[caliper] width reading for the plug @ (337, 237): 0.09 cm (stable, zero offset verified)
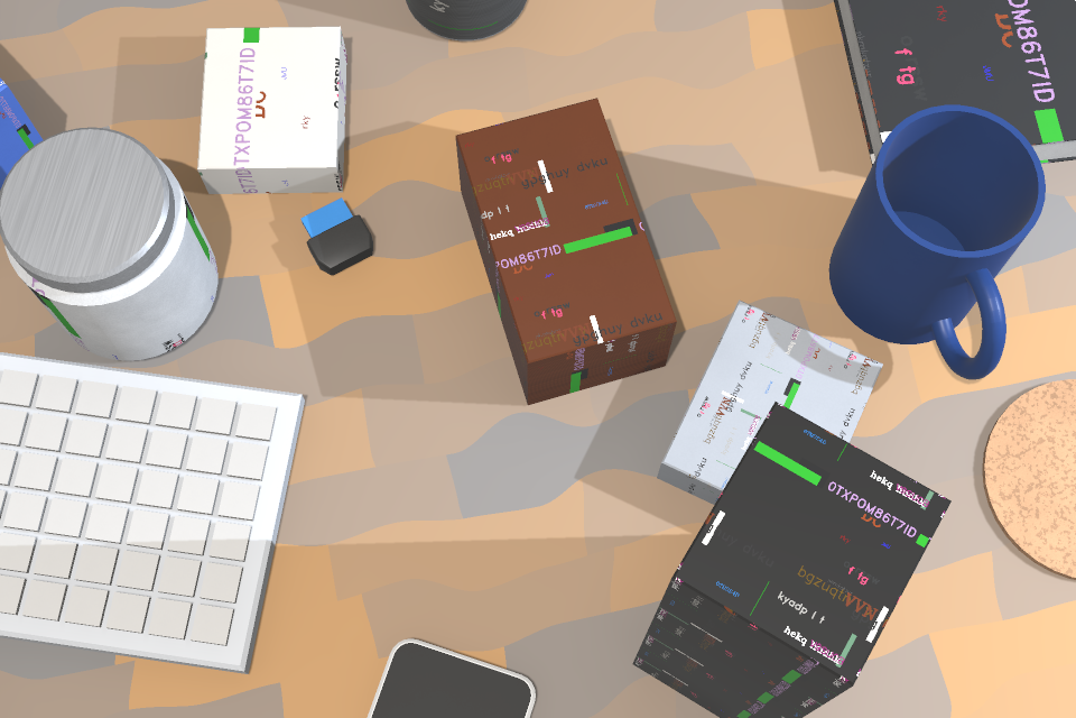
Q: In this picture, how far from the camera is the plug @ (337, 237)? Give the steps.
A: 0.09 cm can't be right, so I'll go by the picture.
Real size ≈ 2.9 cm
Edges: (309, 250), (363, 223)
Size in the image = √((363 − 309)² + (250 − 223)²) = 60 px
Focal length ≈ 1490 px
Depth = focal length × real size ÷ size in the image = 1490 × 2.9 ÷ 60 = 72.0 cm
